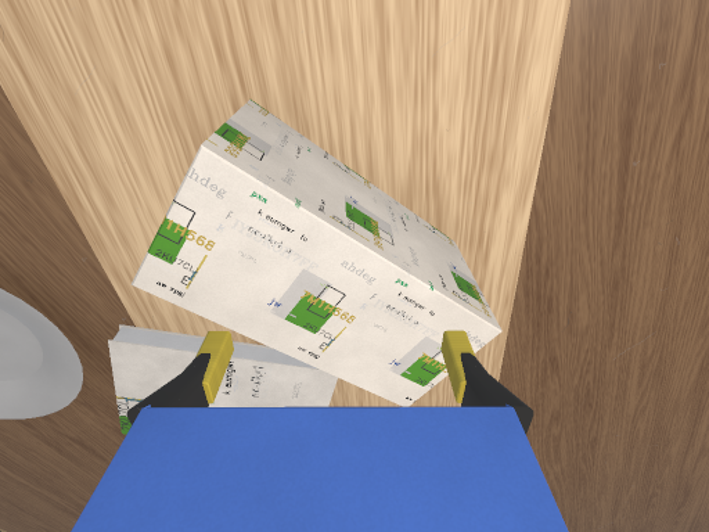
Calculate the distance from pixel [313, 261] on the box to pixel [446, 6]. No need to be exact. 15 cm
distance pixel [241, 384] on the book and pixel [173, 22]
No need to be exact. 26 cm
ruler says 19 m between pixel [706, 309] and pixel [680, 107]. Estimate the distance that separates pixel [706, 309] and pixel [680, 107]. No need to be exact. About 19 cm, going by the photo. Is 19 m a typo?
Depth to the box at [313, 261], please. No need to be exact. 16 cm
